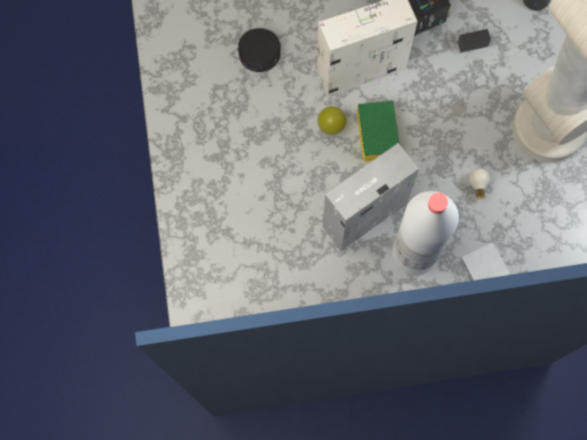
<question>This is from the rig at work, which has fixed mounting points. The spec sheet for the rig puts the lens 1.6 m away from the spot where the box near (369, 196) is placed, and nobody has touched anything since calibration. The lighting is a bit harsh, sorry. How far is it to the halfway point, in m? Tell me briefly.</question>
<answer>That would be 0.8 m.</answer>
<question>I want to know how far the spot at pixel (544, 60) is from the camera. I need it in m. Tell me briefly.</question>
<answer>Depth: 1.9 m.</answer>
